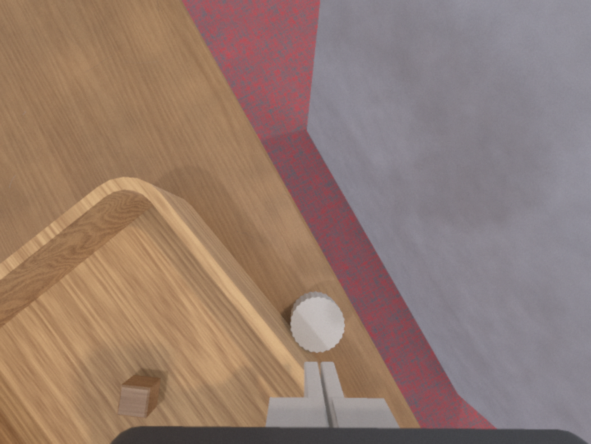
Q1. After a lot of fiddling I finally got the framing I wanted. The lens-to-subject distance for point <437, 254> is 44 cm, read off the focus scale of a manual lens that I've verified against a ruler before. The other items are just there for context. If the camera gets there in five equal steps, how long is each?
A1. 8.8 cm

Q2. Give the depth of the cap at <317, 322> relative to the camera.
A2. 14.6 cm

